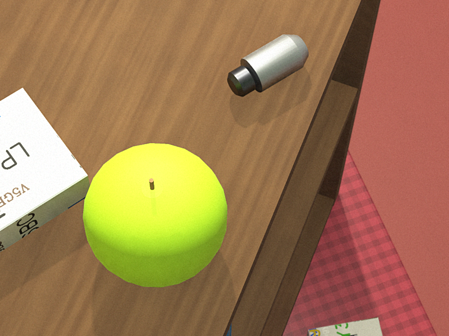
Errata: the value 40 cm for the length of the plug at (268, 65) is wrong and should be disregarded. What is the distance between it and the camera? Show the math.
Actual size ≈ 5.4 cm
Edges: (230, 88), (304, 43)
Size in pixels = √((304 - 230)² + (88 - 43)²) = 87 px
Focal length ≈ 1220 px
Depth = focal length · actual size / size in pixels = 1220 · 5.4 / 87 = 75.7 cm
